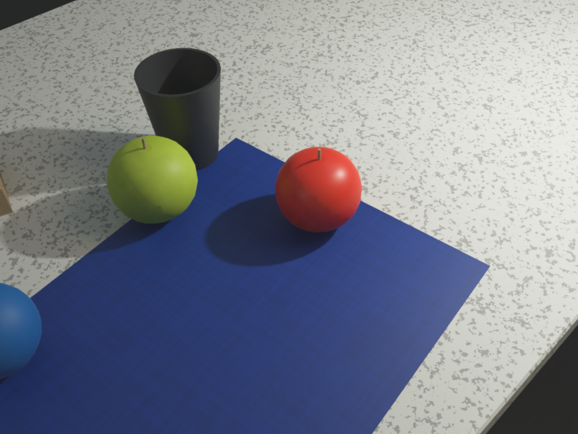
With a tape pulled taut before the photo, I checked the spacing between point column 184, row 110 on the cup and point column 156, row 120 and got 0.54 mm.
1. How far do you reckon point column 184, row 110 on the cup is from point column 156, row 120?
It looks closer to 32 mm, so I'd double-check that 0.54 mm.
